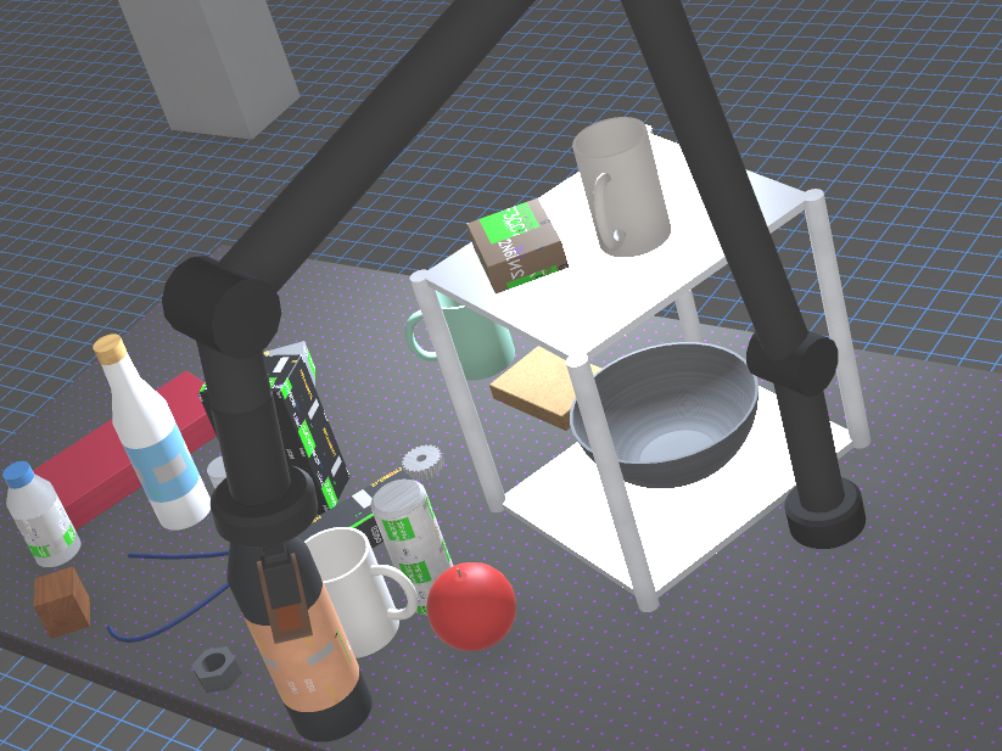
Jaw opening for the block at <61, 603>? 0.05 m
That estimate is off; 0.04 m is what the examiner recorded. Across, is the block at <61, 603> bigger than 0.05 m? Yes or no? no
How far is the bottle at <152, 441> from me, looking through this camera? 1.52 m
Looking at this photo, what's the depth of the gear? 1.53 m
